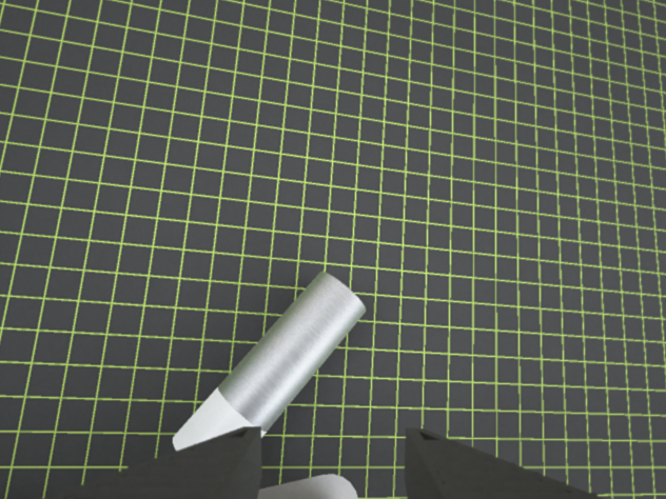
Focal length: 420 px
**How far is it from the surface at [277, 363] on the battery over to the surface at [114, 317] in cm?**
Close to 5.9 cm.

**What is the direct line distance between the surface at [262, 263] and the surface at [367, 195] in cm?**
They're about 4.9 cm apart.

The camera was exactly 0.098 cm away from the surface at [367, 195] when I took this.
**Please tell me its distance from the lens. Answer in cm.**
I think there's been a mix-up: it looks like 16.6 cm, not 0.098 cm.

